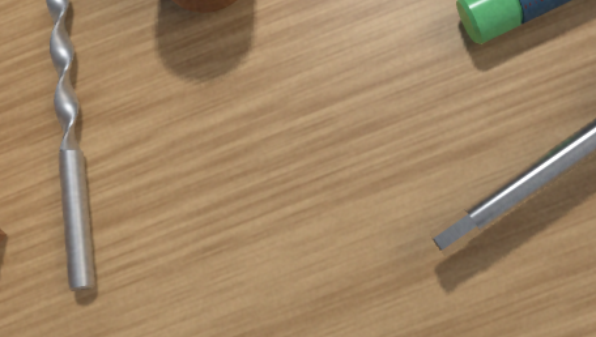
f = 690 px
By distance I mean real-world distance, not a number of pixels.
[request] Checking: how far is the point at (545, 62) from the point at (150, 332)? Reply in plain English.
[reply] About 12 cm apart.
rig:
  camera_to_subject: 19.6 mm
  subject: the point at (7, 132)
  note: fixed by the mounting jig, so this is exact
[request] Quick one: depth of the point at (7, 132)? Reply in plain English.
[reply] I think there's been a mix-up: it looks like 19.6 cm, not 19.6 mm.
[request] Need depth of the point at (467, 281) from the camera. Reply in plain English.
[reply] It's 16.4 cm away.
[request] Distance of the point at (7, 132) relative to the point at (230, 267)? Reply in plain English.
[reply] About 7.4 cm apart.
